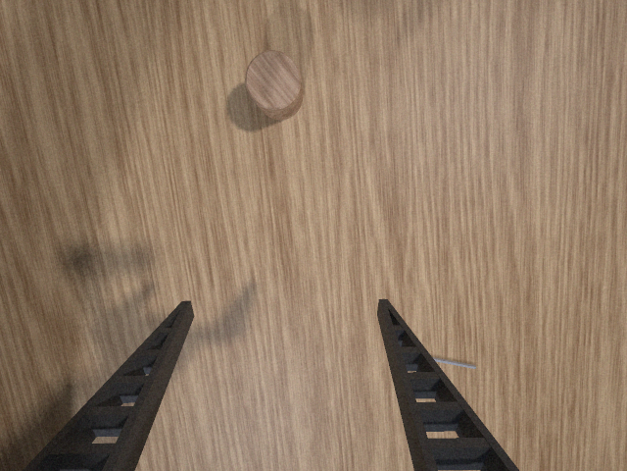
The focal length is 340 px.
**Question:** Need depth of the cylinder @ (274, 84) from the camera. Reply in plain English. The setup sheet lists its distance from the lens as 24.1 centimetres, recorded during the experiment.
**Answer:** In camera coordinates, the cylinder @ (274, 84) has a depth of 24.1 centimetres.

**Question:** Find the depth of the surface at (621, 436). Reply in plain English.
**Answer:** The z-distance from the camera to the surface at (621, 436) is 35.2 centimetres.

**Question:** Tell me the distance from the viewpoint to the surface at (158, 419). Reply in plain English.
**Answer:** Relative to the camera, the surface at (158, 419) sits at a depth of 34.8 centimetres.

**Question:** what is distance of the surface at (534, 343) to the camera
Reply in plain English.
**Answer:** The z-distance from the camera to the surface at (534, 343) is 33.3 centimetres.

